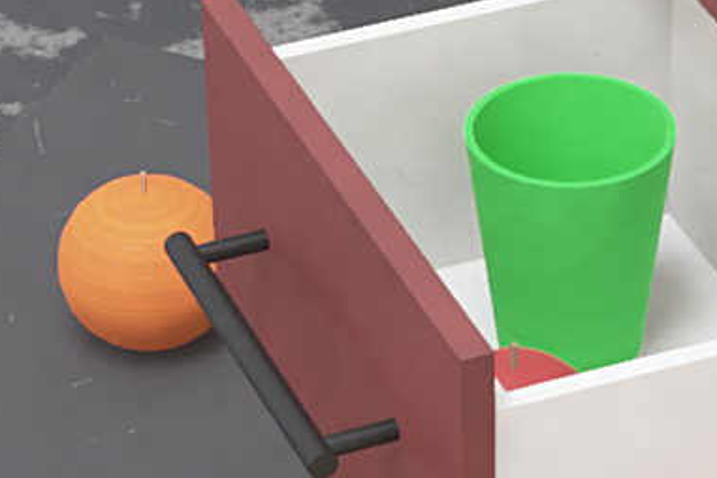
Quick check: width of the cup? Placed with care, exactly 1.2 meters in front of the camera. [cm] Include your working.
Depth = 120.0 cm, as given
Edge pixels: (476, 205), (660, 236)
Apparent size = √((660 − 476)² + (236 − 205)²) = 187 px
Focal length ≈ 4590 px
Physical size = depth × apparent size ÷ focal length = 120.0 × 187 ÷ 4590 = 4.9 cm
